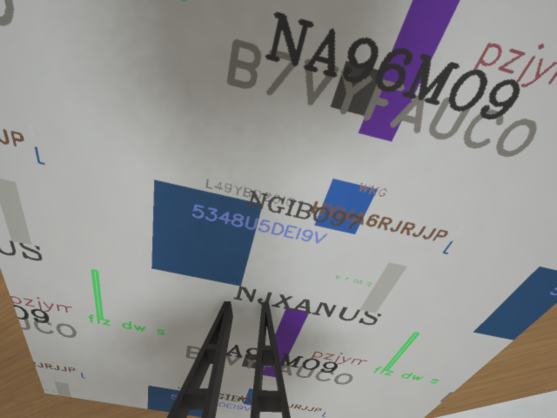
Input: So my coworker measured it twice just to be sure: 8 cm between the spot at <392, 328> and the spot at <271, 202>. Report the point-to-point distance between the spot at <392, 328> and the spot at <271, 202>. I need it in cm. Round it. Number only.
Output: 8
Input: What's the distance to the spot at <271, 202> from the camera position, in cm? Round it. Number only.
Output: 11
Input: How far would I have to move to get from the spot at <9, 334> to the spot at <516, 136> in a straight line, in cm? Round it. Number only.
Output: 21
